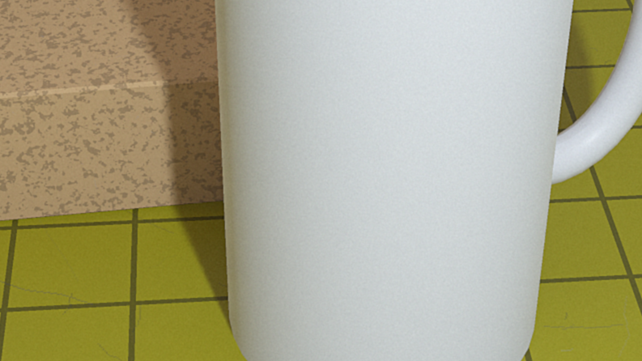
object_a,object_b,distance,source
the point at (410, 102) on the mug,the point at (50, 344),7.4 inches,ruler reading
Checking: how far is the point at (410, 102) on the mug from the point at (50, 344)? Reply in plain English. Measured point to point, the point at (410, 102) on the mug and the point at (50, 344) are 7.4 inches apart.
